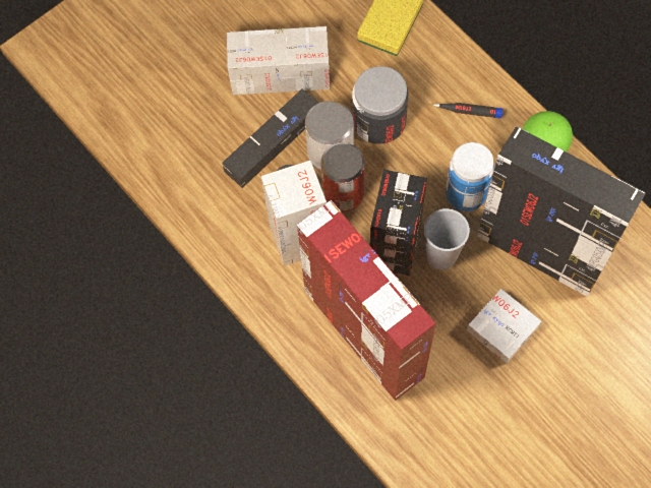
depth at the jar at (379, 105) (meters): 1.9
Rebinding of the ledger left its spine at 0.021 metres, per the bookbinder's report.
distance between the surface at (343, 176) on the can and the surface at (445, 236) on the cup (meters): 0.2
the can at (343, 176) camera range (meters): 1.8
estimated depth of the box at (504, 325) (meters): 1.8
